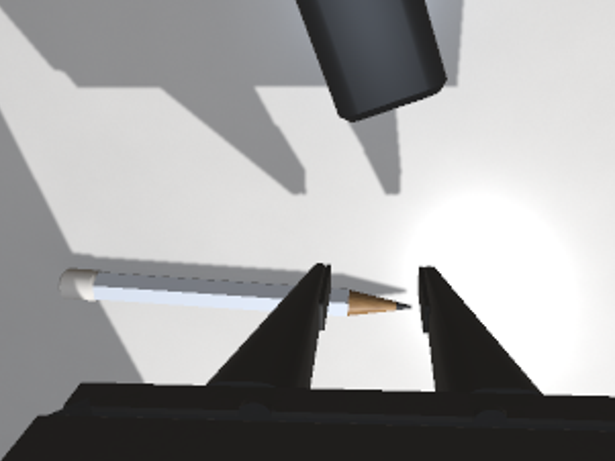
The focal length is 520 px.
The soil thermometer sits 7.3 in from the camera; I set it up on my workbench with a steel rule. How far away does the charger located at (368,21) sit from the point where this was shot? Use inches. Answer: 4.2
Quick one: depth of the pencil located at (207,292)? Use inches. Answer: 6.4
